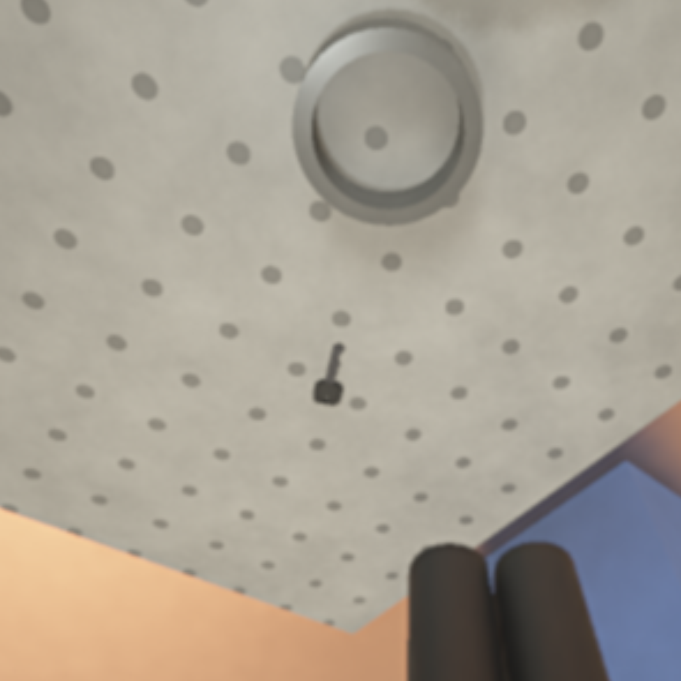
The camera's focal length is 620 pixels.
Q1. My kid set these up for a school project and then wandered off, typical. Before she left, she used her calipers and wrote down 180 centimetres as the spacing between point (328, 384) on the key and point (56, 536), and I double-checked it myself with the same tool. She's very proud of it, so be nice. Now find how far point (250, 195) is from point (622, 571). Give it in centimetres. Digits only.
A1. 154.8

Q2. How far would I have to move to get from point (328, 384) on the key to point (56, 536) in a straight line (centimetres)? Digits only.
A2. 180

